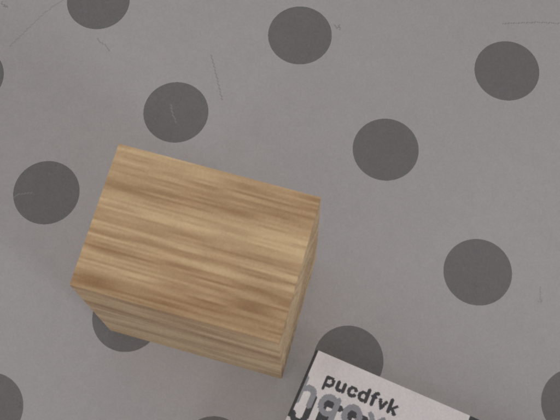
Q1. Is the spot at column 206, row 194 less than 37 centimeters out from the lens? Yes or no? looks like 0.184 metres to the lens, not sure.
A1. Yes.

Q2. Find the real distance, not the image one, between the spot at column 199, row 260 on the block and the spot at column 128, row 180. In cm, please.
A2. About 3.2 centimeters.

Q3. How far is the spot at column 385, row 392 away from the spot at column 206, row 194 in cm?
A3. About 9.1 centimeters.

